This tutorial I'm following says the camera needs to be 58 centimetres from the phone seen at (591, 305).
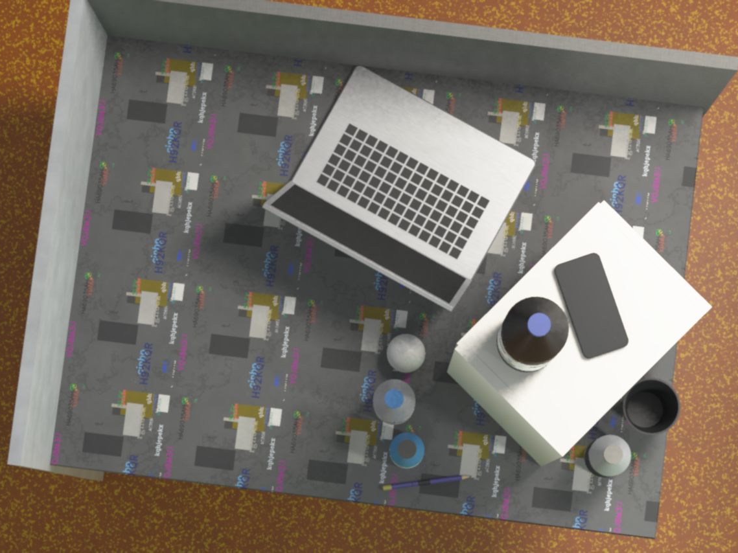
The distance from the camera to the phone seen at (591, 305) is 376 centimetres.
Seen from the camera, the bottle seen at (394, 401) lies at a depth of 413 centimetres.
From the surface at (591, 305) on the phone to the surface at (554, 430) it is 19 centimetres.
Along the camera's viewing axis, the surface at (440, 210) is 432 centimetres out.
